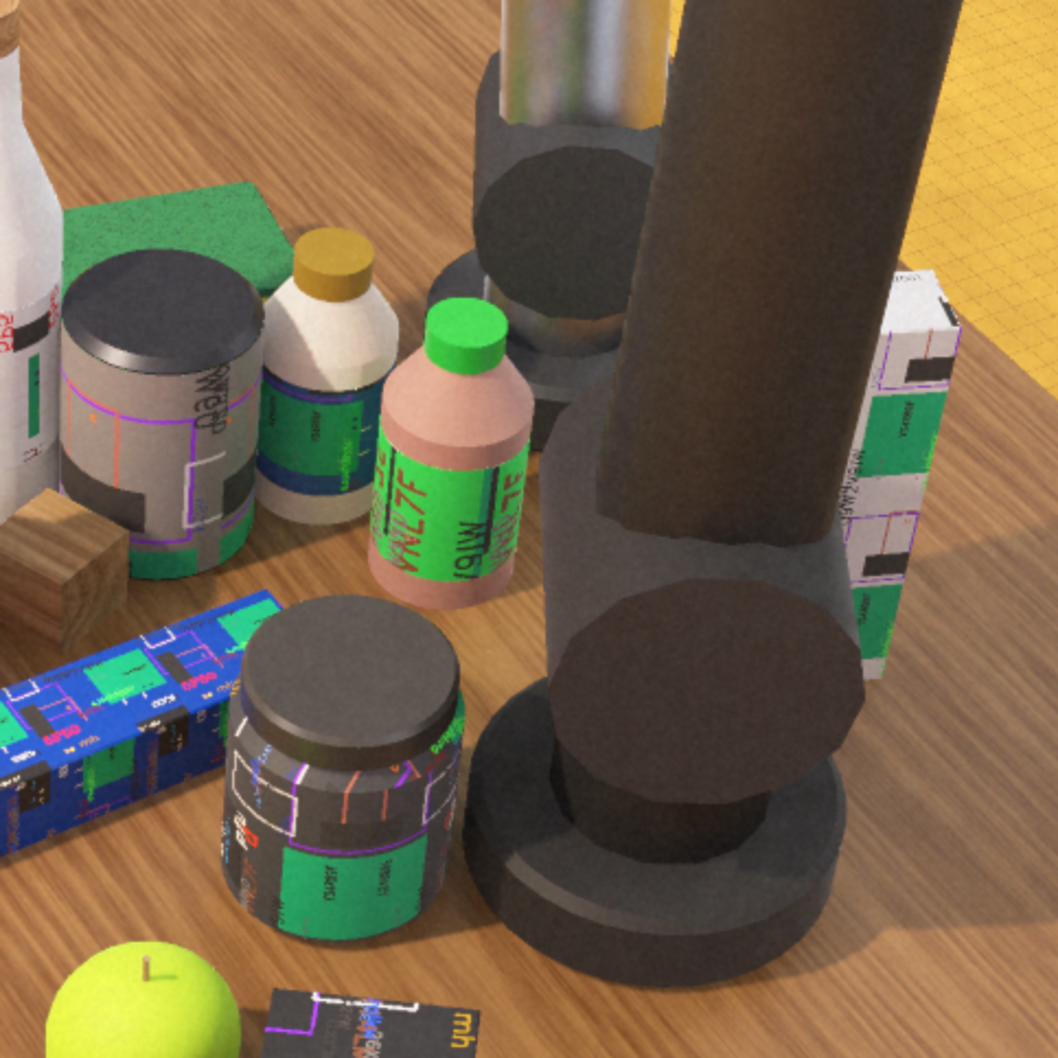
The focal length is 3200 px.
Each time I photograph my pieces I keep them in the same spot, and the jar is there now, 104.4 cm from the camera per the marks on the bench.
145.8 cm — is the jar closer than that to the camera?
Yes.
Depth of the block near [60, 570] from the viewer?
It's 116.6 cm away.
